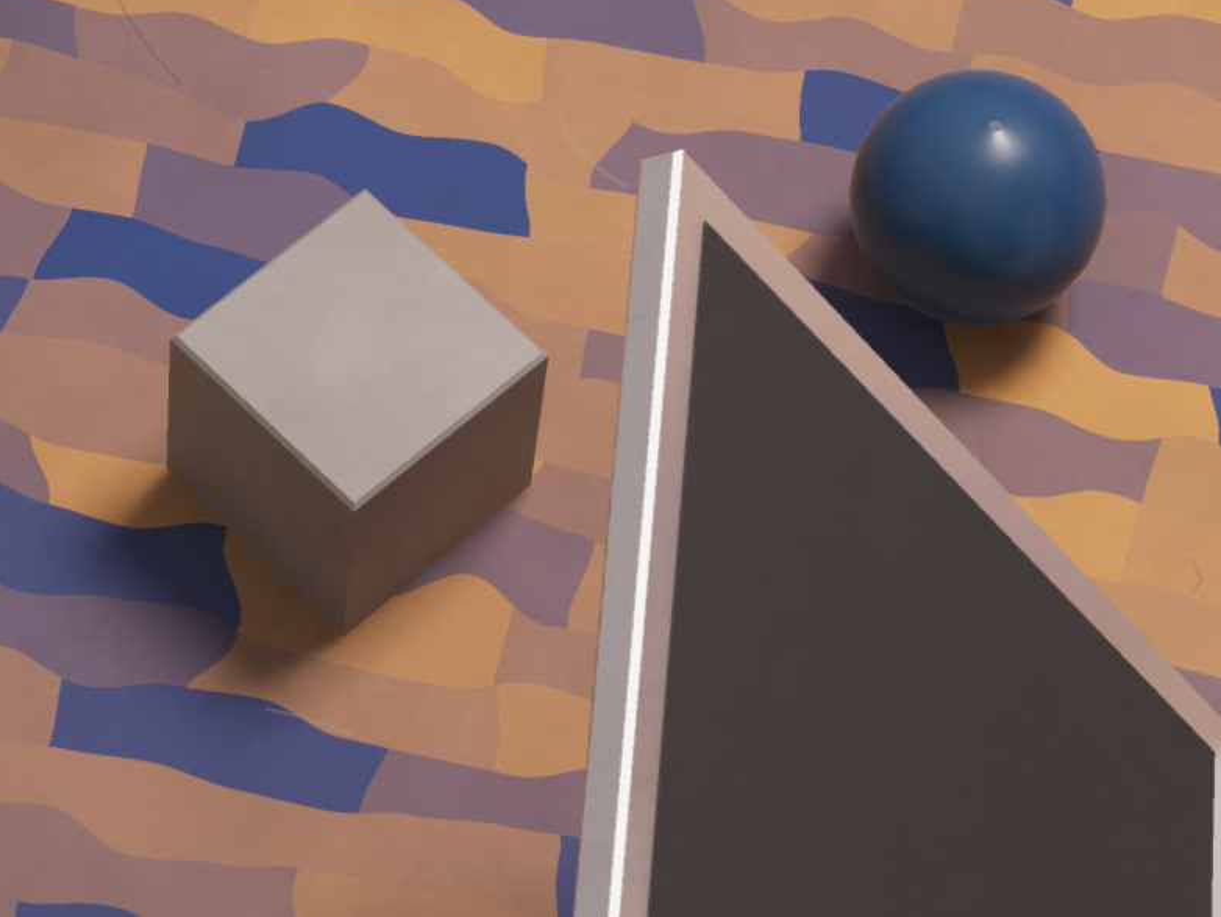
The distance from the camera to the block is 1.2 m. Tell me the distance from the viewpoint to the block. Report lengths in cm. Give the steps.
Distance from the camera: about 120.0 cm, as given
Answer: 120.0 cm
